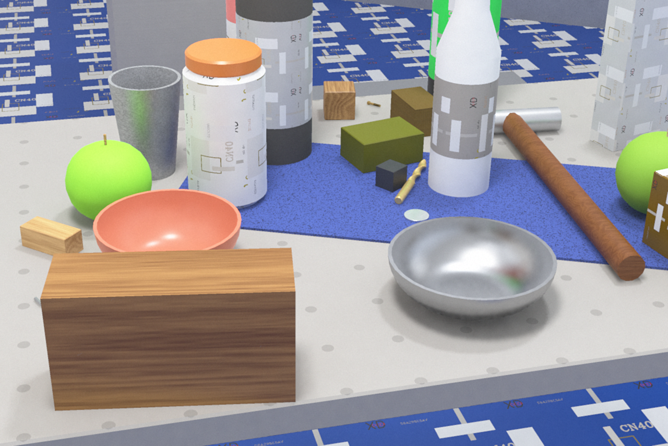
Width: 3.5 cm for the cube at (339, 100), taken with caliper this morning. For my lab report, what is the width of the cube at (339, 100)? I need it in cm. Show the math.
True size ≈ 3.5 cm, as given
There's nothing to calculate: the width is 3.5 cm.
